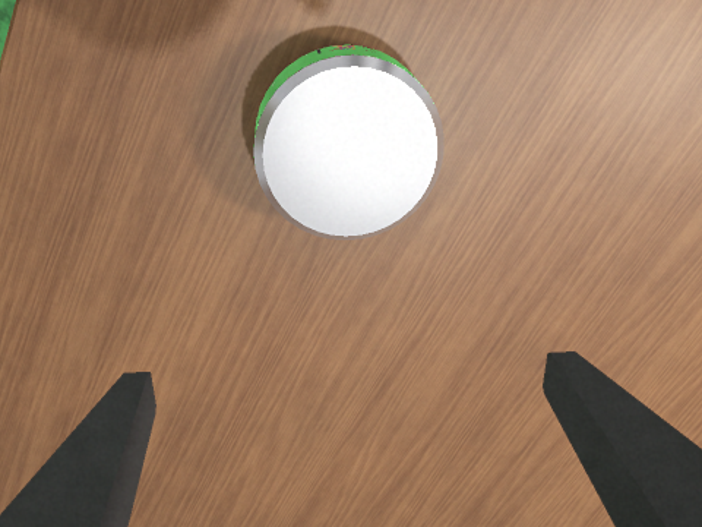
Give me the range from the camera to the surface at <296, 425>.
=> Around 16 inches.
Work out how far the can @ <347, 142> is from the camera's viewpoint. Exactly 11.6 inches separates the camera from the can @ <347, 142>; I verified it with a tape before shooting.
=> 11.6 inches.
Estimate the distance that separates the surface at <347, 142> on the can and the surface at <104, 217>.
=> Around 5.2 inches.
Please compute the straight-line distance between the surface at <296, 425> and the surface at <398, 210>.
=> Around 6.5 inches.
